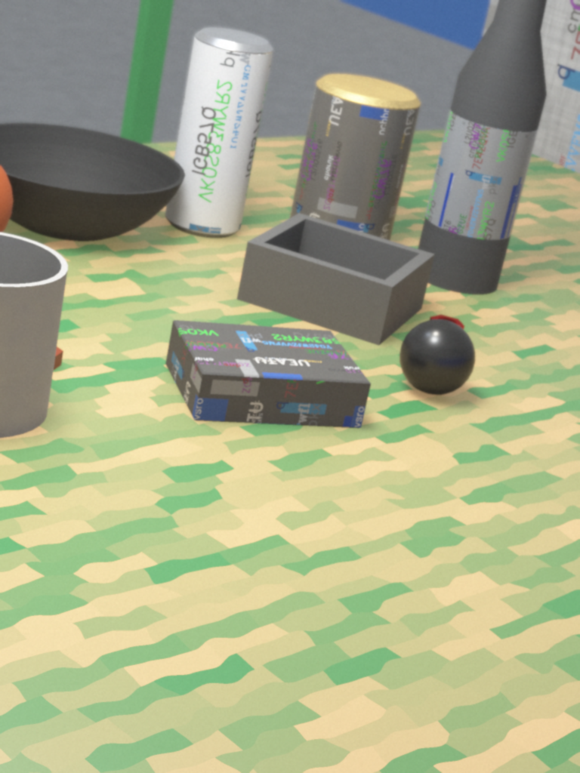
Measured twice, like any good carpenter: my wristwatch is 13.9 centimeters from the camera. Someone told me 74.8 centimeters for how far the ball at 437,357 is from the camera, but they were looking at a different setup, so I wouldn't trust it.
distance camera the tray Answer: ~95 centimeters
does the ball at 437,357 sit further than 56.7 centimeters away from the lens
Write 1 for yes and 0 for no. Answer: 1
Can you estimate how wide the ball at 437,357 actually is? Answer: ~4.2 centimeters
